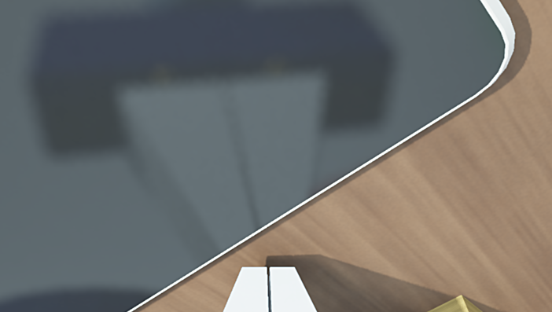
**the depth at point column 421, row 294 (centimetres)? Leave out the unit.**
14.5

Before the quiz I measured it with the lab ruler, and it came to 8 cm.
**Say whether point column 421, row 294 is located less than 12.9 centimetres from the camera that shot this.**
yep

